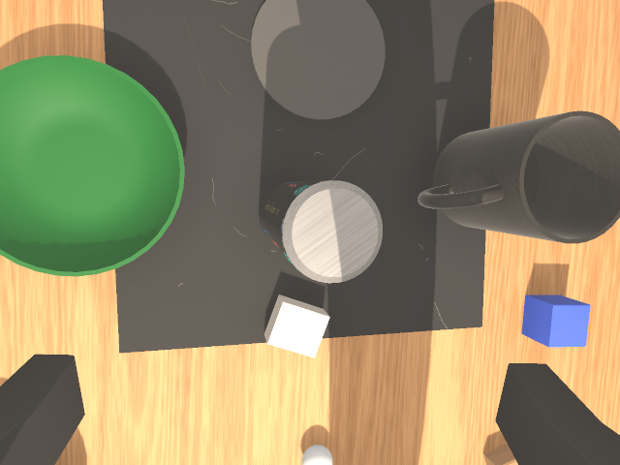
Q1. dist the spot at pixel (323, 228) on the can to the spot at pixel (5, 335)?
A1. About 10.1 inches, straight-line.

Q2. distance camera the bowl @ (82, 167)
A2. The bowl @ (82, 167) sits about 12.8 inches away.

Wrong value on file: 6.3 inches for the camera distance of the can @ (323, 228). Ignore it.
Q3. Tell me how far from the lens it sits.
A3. 9.1 inches from the camera.

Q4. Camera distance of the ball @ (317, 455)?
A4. Estimated at 14.4 inches.

